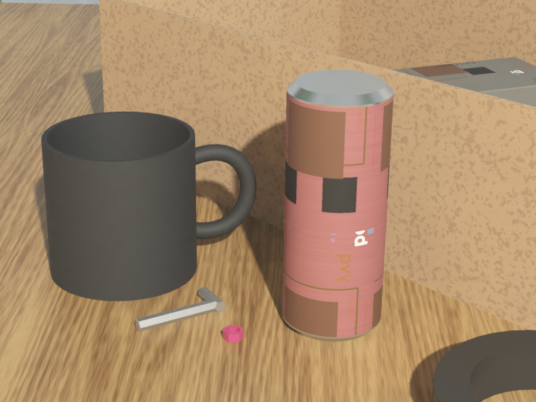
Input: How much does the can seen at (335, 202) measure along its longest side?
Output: 14 centimetres
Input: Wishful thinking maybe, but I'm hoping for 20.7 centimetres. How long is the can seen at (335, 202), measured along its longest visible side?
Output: 14 centimetres
